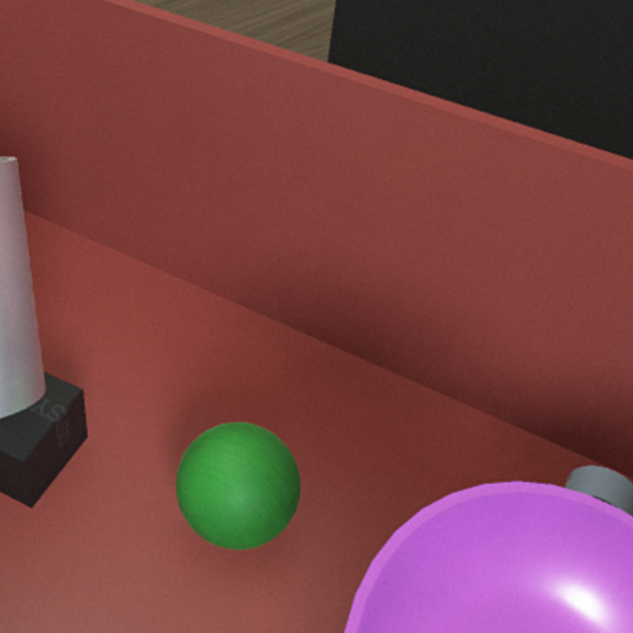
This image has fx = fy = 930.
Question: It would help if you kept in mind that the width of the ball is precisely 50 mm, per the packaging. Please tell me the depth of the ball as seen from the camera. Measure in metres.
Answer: 0.366

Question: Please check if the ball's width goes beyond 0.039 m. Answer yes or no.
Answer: Yes

